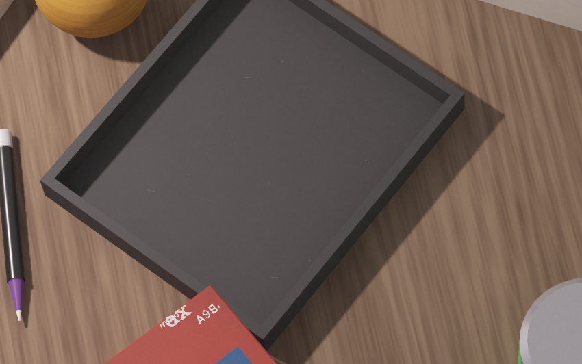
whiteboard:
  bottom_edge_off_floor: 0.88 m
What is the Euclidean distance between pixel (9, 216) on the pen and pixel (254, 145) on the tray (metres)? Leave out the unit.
0.15
